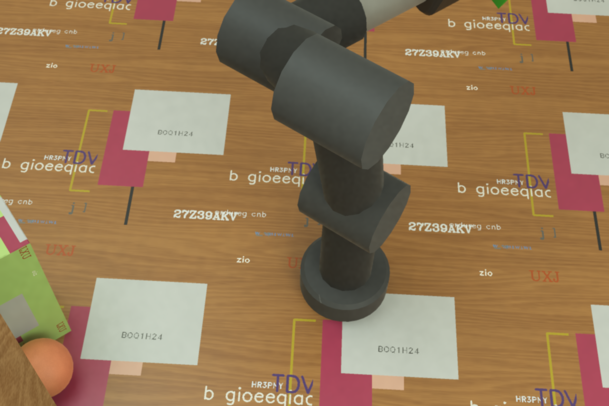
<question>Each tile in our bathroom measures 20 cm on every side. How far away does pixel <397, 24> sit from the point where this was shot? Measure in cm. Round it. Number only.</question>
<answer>112</answer>
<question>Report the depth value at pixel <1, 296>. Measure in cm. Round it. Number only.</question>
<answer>76</answer>
